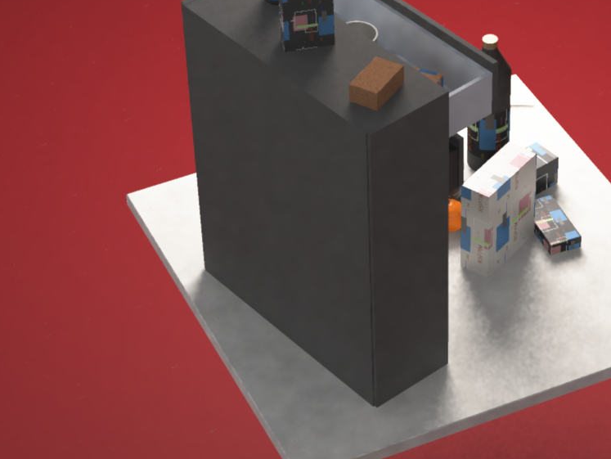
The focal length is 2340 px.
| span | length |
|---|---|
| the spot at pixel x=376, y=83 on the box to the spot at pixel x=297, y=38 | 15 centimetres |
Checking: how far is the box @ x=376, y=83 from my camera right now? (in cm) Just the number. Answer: 291
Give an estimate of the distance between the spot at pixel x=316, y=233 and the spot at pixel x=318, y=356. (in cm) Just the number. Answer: 23
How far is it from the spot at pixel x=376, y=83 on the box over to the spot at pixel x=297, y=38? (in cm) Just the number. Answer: 15
